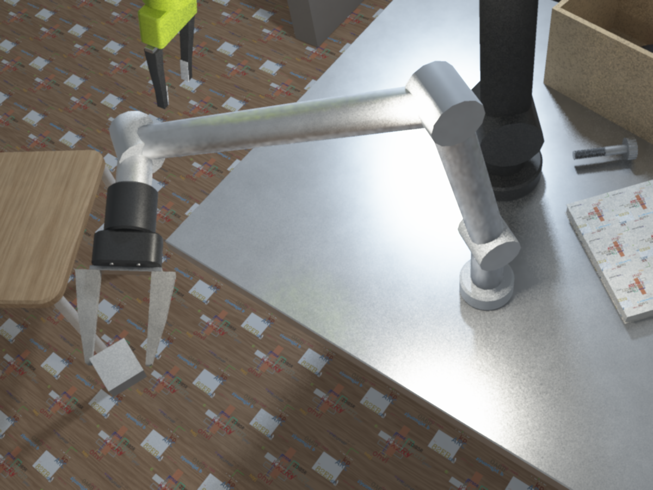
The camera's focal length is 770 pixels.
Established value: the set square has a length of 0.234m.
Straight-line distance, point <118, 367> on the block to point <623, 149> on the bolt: 0.869m.
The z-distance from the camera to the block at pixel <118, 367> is 0.941m.
